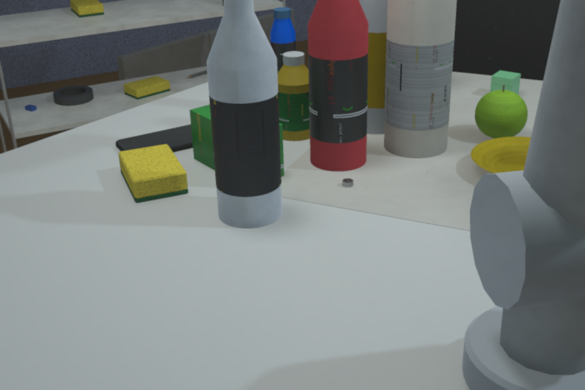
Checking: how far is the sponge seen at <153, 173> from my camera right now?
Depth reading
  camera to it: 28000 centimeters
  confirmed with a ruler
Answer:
I think there's been a mix-up: it looks like 96.1 centimeters, not 28000 centimeters.
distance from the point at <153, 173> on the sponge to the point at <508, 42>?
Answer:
83.2 centimeters
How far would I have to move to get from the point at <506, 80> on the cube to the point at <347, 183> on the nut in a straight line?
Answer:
It comes to 42 centimeters.
